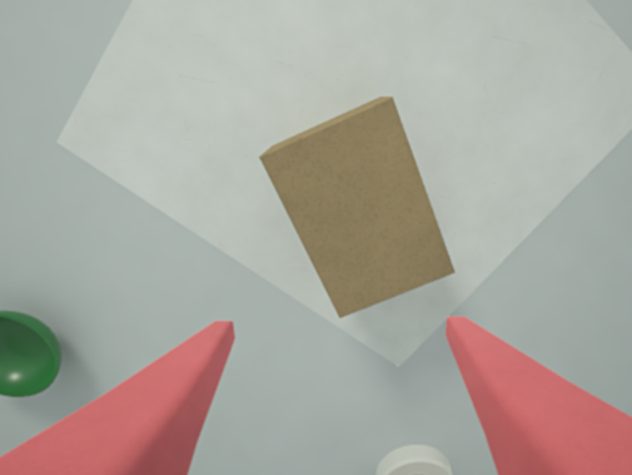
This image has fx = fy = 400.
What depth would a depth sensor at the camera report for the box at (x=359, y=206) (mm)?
282 millimeters
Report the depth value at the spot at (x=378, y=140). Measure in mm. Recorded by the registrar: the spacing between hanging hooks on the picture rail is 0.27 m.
267 millimeters
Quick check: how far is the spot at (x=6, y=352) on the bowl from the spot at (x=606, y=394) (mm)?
634 millimeters
